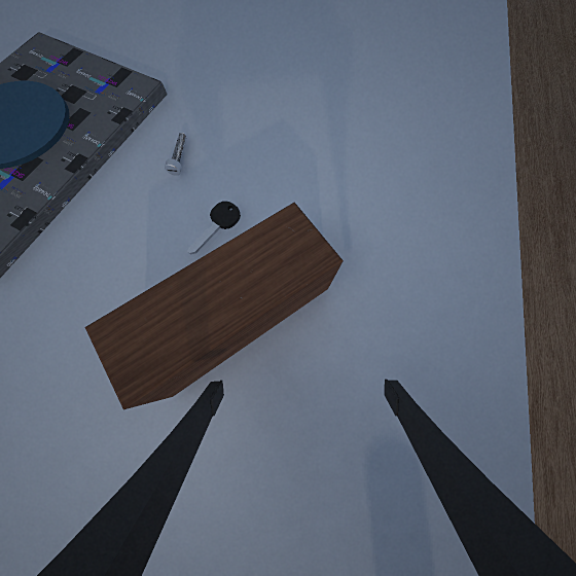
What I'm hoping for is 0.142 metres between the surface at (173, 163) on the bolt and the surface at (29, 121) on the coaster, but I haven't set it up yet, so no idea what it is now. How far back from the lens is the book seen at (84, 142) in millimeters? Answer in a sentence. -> The book seen at (84, 142) is at a depth of 195mm.
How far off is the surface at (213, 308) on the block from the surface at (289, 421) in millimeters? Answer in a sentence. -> The vector from the surface at (213, 308) on the block to the surface at (289, 421) has a length of 84mm.
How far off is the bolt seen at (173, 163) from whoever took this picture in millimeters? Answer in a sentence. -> Seen from the camera, the bolt seen at (173, 163) lies at a depth of 190mm.
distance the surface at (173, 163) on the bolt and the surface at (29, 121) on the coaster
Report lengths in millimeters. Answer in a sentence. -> A straight line from the surface at (173, 163) on the bolt to the surface at (29, 121) on the coaster would be 119mm long.
